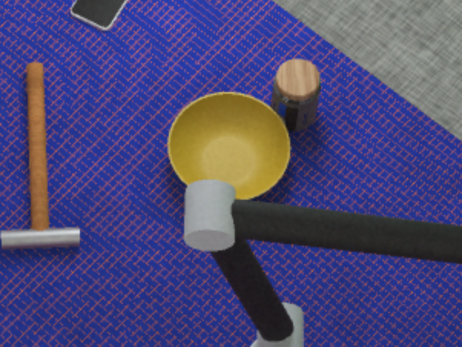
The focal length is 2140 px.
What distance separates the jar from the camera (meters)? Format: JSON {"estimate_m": 3.03}
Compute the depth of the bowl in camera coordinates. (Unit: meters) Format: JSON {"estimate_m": 3.11}
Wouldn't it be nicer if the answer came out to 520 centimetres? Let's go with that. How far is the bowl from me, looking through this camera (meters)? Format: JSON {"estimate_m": 3.11}
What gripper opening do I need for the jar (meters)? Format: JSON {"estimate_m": 0.07}
